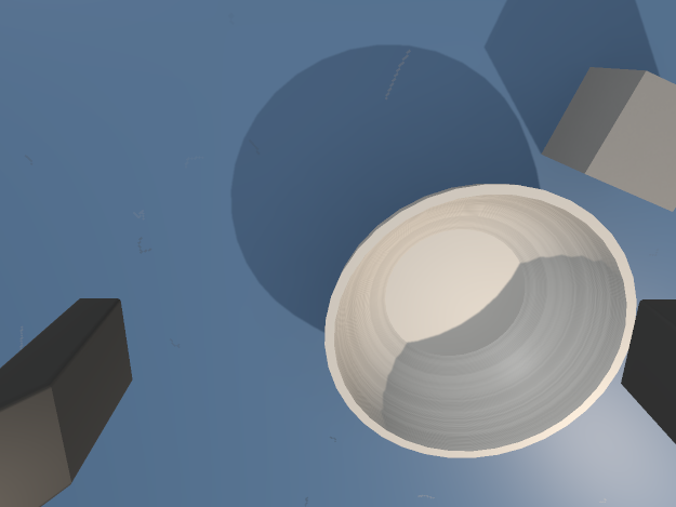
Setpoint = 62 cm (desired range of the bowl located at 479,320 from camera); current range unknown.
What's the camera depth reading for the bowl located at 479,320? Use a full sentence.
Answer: The bowl located at 479,320 is at a depth of 20.4 cm.
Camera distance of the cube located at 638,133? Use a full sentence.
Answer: The distance from the camera to the cube located at 638,133 is 15.5 cm.
